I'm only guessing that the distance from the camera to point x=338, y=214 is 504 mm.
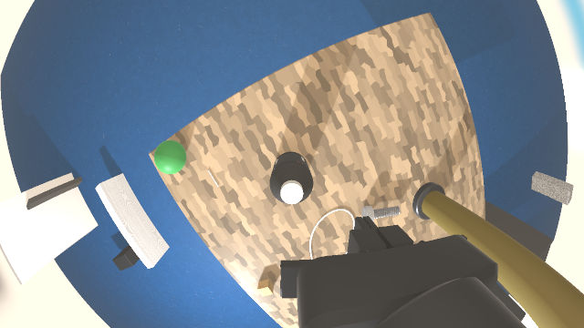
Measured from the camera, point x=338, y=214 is 434 mm away.
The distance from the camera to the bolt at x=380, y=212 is 406 mm.
